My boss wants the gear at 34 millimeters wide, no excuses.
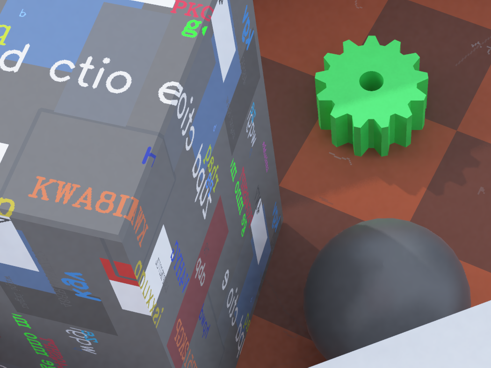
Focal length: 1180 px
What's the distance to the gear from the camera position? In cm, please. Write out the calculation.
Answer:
True span ≈ 3.0 cm
Endpoints: (316, 96), (427, 96)
Span in the image = 427 − 316 = 111 px
Depth = focal length × true span / span in the image = 1180 × 3.0 / 111 = 31.9 cm
